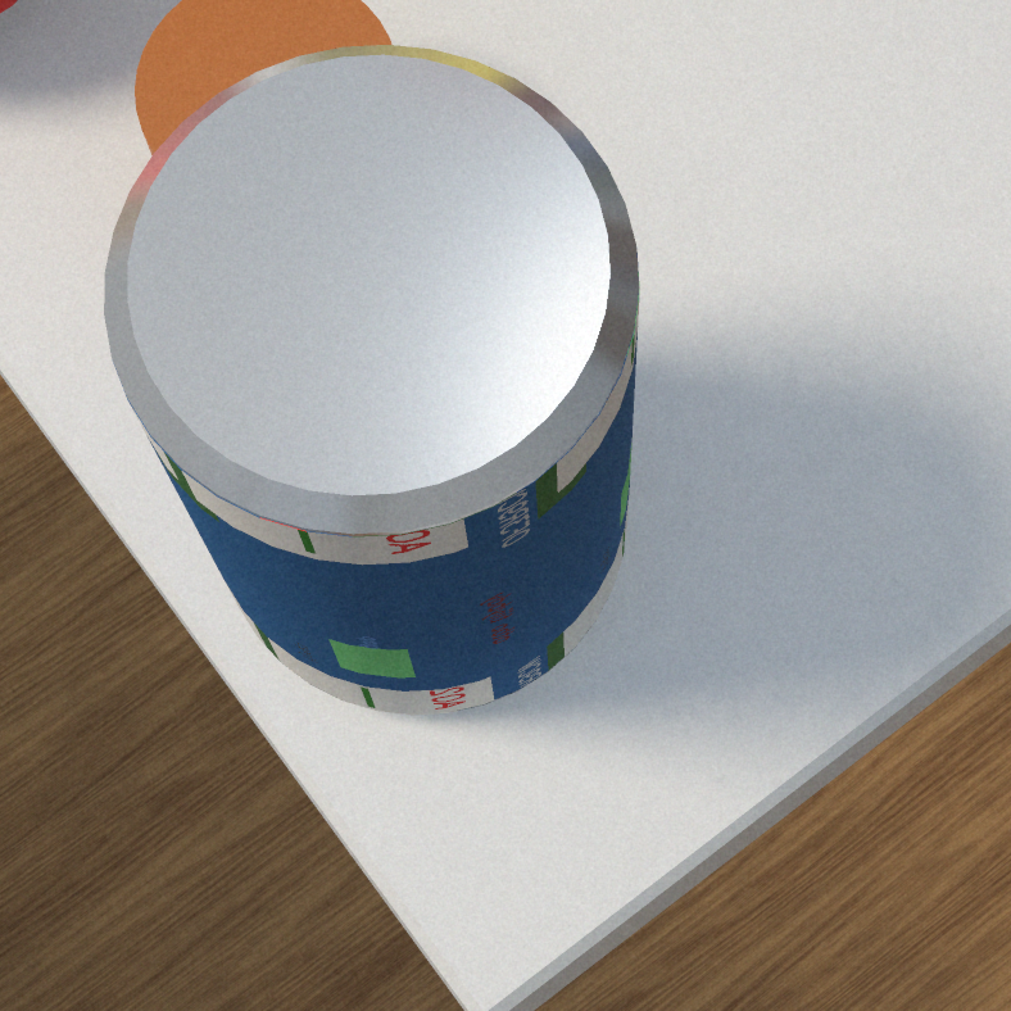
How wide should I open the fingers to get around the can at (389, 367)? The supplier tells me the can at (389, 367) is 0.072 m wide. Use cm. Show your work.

Physical size ≈ 7.2 cm (your figure)
There's nothing to calculate: the width is 7.2 cm.
